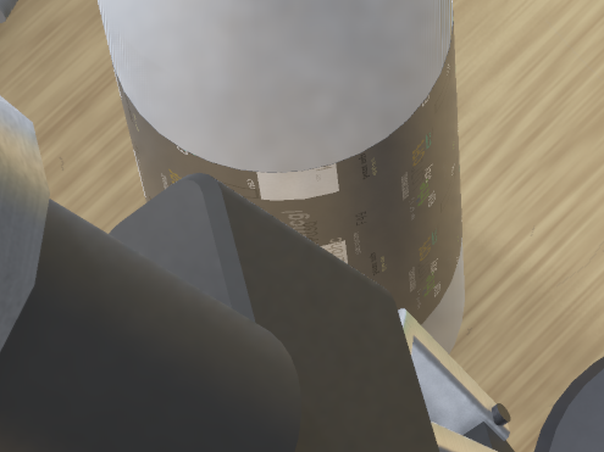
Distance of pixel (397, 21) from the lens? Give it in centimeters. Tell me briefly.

Estimated at 67.2 cm.

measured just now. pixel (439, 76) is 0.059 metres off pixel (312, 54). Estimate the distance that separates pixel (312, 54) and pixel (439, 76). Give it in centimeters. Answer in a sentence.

It comes to 5.9 cm.

